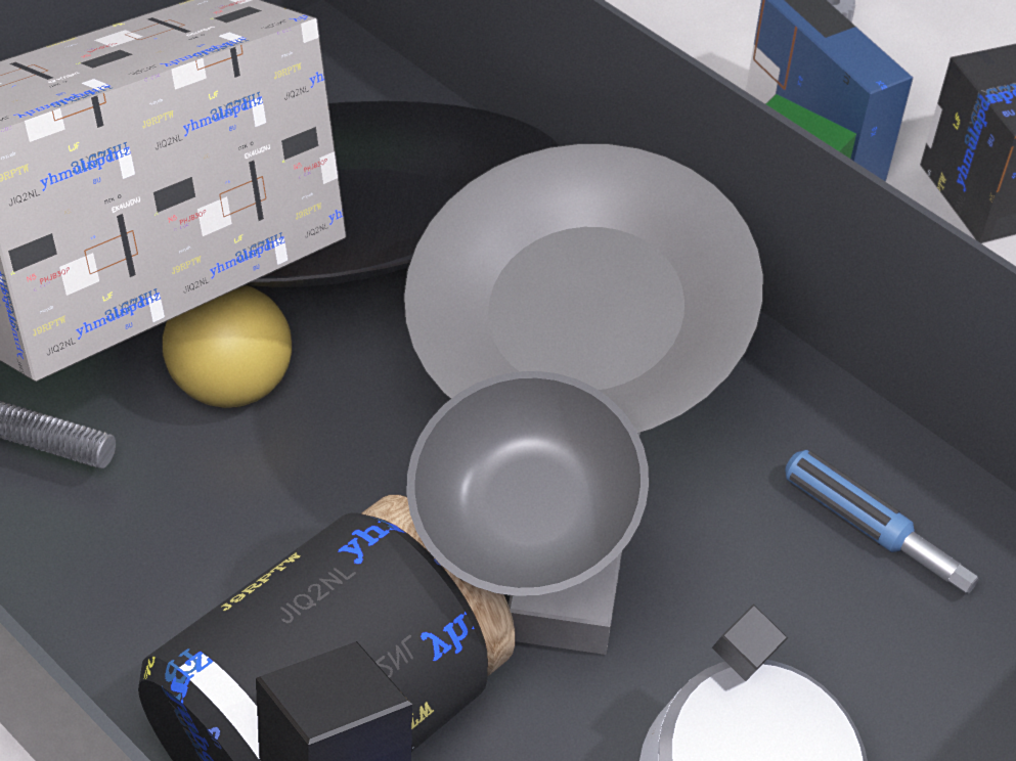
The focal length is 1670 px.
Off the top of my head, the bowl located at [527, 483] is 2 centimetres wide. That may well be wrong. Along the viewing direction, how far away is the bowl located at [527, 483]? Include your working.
Physical span ≈ 9.0 cm
Opposite edges: (407, 483), (648, 483)
Span in pixels = 648 - 407 = 241 px
Depth = focal length × physical span / span in pixels = 1670 × 9.0 / 241 = 62.4 cm
